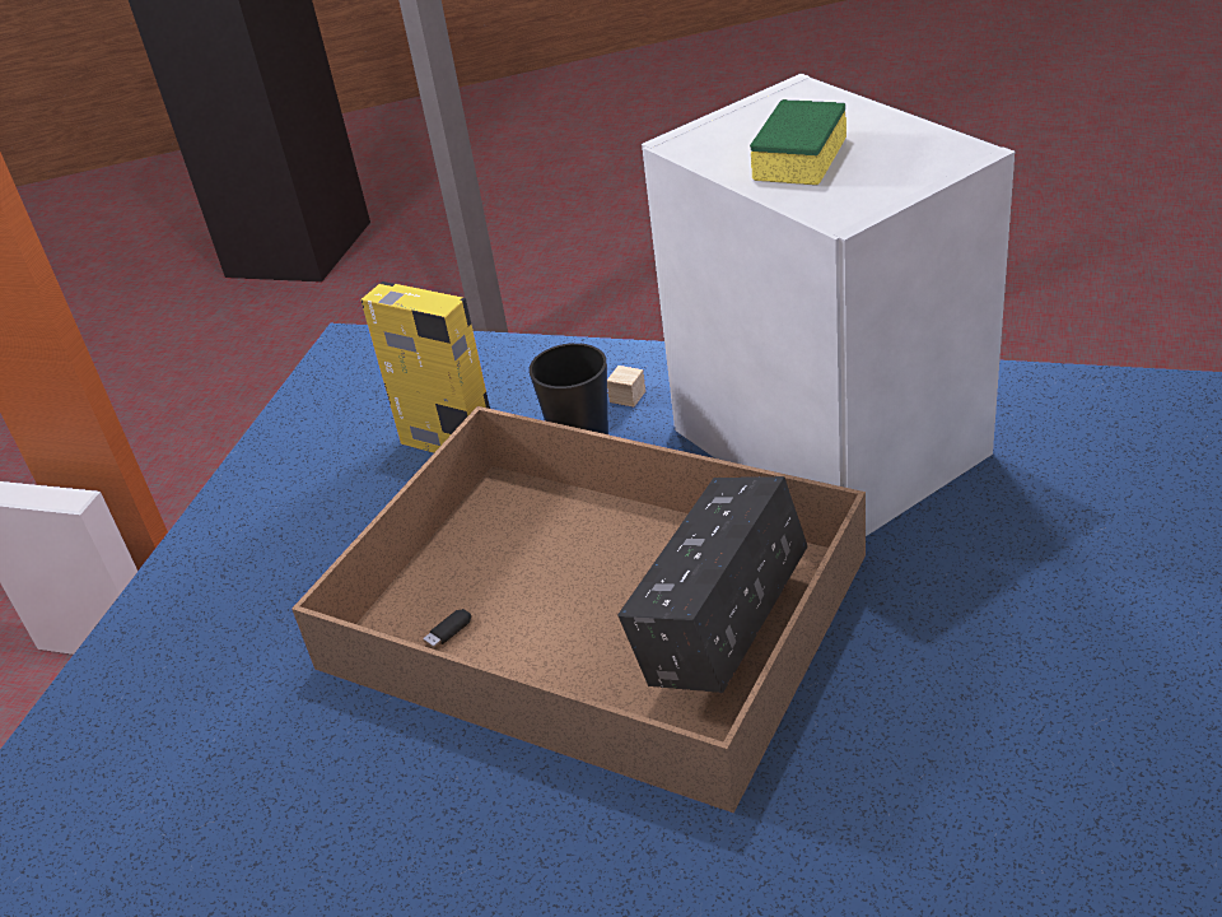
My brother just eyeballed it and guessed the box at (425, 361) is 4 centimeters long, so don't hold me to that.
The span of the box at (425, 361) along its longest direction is 16 centimeters.
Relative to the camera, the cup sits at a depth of 127 centimeters.
